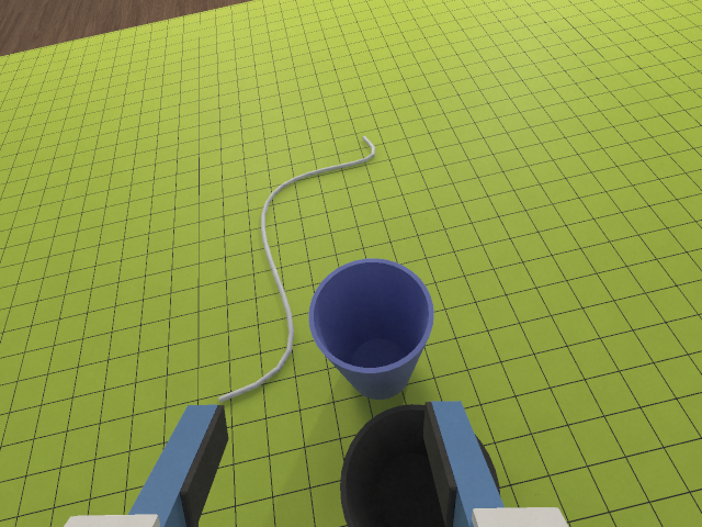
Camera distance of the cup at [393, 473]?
approx. 288 mm
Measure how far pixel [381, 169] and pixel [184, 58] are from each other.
approx. 399 mm
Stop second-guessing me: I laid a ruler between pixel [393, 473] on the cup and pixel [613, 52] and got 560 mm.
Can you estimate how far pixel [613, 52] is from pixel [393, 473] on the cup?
560 mm
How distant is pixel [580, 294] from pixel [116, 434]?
approx. 398 mm
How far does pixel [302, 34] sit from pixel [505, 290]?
approx. 498 mm
